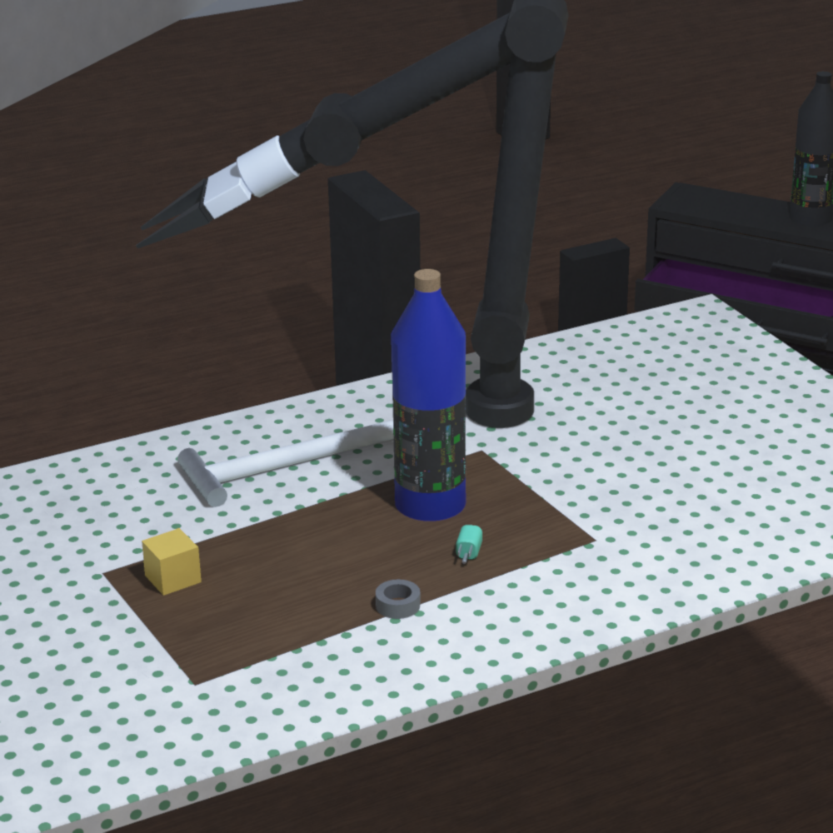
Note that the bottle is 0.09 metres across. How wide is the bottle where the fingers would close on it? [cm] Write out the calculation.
True size = 9.0 cm (your figure)
There's nothing to calculate: the width is 9.0 cm.
